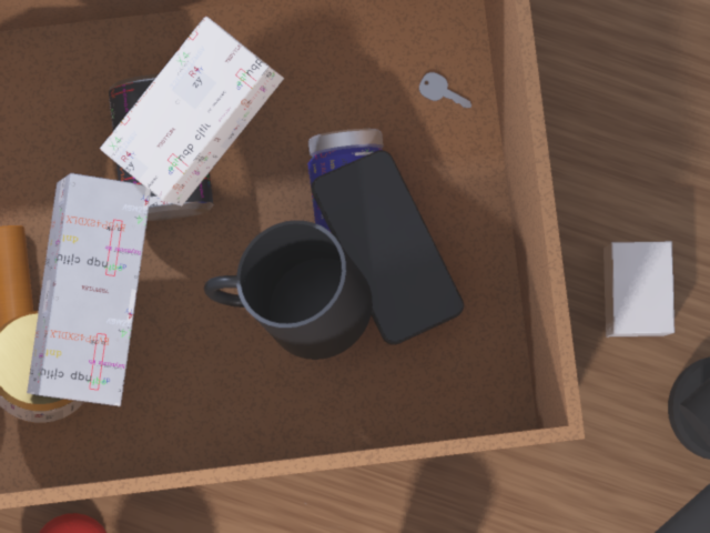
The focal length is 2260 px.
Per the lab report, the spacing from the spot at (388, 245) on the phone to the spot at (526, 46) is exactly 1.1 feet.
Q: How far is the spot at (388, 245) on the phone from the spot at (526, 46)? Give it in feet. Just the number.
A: 1.1
